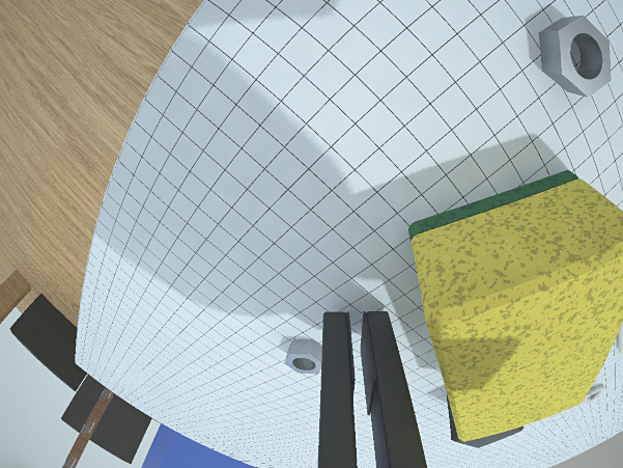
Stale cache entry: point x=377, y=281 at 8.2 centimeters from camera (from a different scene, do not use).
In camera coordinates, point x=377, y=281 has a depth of 10 centimeters.
